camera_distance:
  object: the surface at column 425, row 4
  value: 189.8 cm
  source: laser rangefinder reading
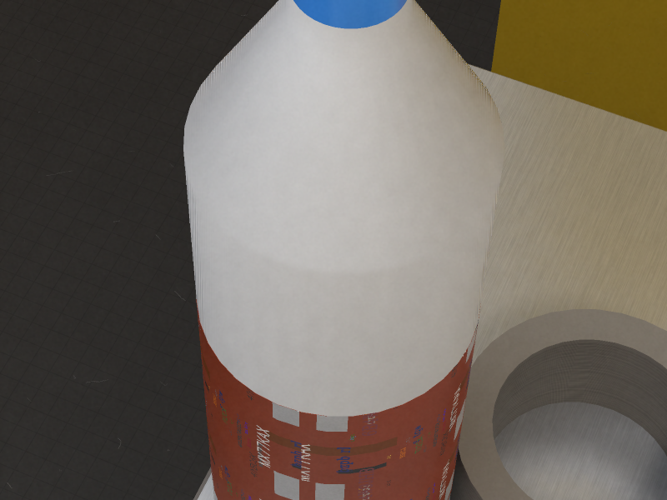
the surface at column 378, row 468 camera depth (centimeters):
63.9
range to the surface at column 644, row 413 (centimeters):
79.4
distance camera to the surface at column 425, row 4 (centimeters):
189.8
